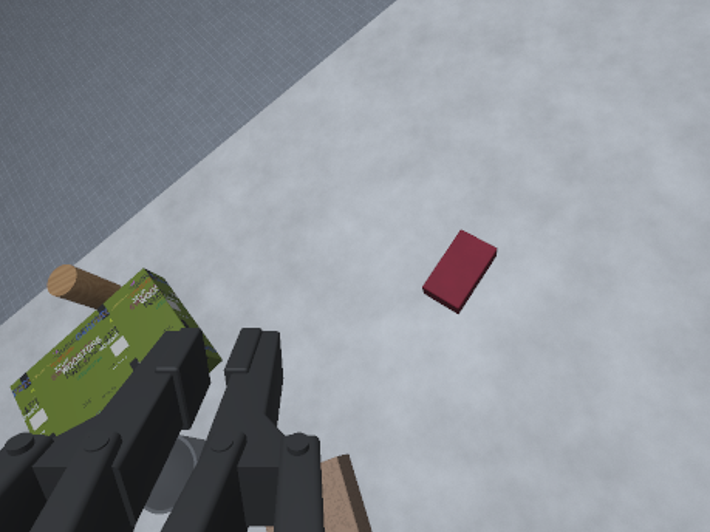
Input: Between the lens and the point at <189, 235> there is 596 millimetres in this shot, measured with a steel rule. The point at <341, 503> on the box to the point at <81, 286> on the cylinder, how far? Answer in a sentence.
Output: Taking depth into account, the point at <341, 503> on the box and the point at <81, 286> on the cylinder are 387 millimetres apart.
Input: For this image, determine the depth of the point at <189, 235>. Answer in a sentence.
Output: The point at <189, 235> sits 596 millimetres from the camera.
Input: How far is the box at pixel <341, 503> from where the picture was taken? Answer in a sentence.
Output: The box at pixel <341, 503> has a depth from the camera of 396 millimetres.
